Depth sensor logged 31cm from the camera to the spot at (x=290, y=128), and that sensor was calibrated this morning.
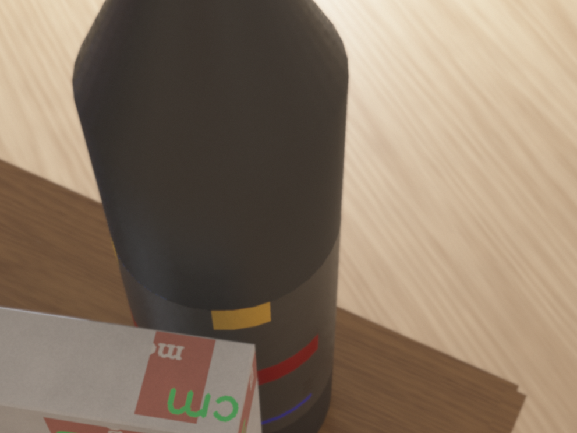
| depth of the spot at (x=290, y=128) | 31cm. |
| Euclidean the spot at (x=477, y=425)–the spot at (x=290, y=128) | 25cm. |
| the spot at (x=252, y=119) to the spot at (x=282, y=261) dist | 7cm. |
